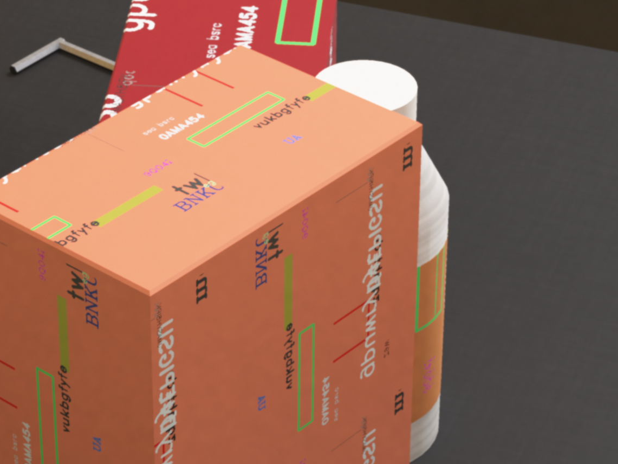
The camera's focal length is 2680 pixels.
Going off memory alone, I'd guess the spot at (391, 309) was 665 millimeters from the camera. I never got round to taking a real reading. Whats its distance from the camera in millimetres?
708 millimeters
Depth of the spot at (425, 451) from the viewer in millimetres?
822 millimeters
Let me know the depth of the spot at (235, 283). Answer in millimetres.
646 millimeters
